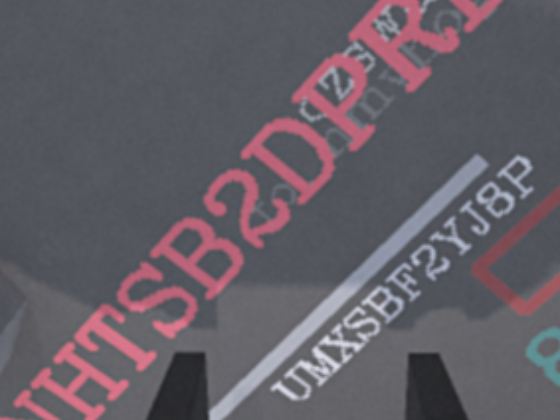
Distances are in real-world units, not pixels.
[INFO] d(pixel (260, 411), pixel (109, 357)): 3.9 cm
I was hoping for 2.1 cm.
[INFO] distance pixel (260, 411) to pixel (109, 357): 3.9 cm
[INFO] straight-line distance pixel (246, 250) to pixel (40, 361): 6 cm
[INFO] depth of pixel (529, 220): 13.6 cm
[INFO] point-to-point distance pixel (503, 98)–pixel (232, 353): 8.7 cm
